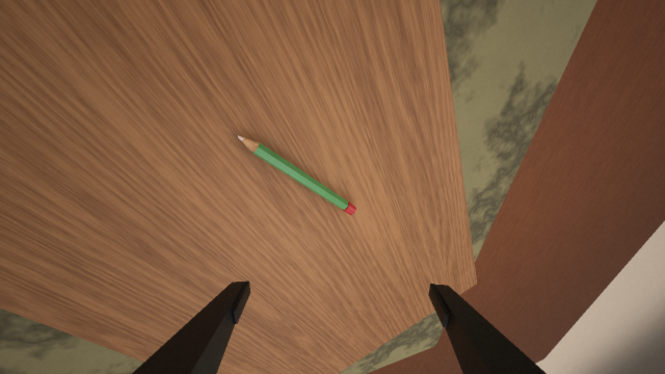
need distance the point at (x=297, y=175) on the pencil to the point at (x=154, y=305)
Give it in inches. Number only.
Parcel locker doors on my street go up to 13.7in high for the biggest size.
6.6
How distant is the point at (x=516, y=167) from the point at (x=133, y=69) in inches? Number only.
14.3
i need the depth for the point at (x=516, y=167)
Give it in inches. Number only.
12.3
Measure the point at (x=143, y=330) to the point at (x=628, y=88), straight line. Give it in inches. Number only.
95.5
